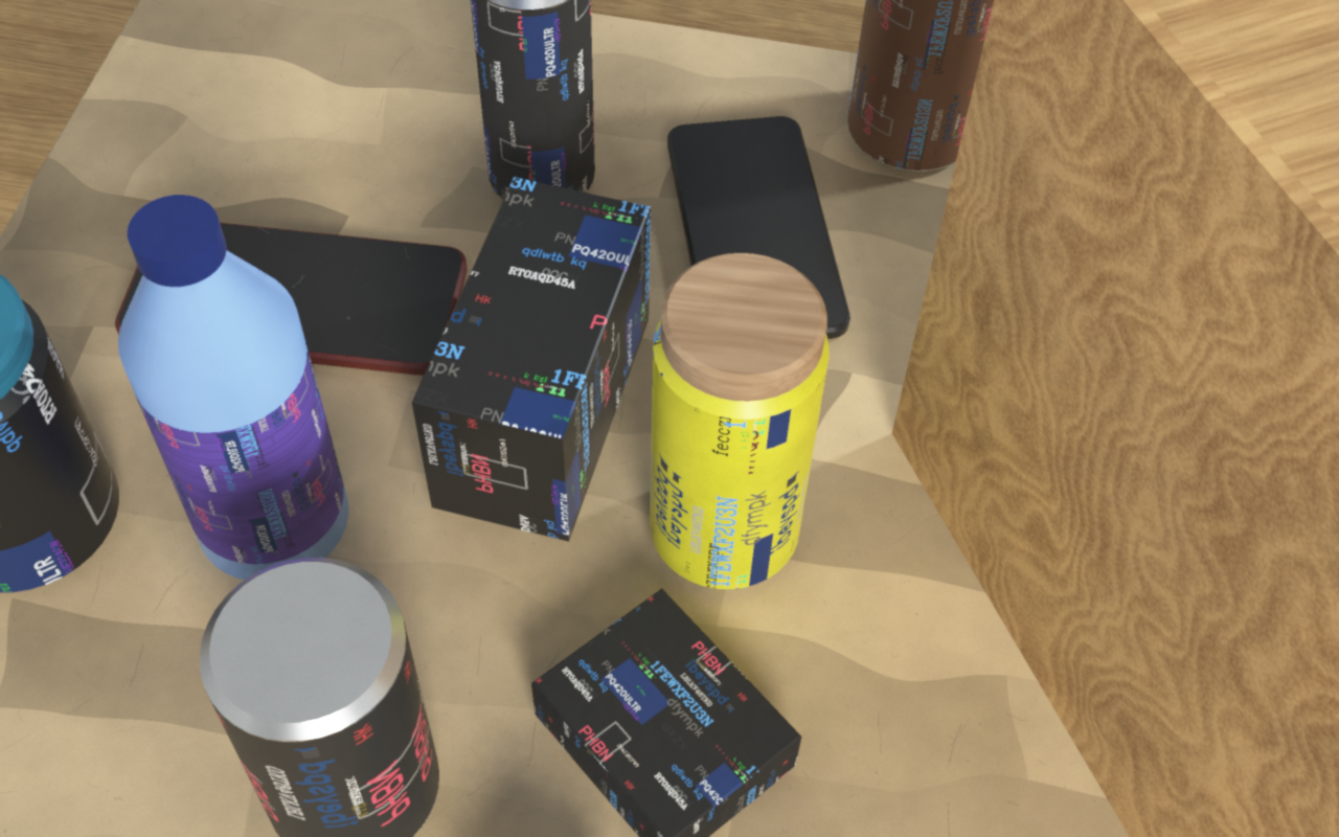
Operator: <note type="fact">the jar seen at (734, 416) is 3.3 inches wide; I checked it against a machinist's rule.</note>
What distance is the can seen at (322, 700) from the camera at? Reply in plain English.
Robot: That's 27.2 inches.
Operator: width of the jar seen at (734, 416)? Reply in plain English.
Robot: 3.3 inches
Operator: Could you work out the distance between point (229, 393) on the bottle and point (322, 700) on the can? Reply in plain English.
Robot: 6.6 inches
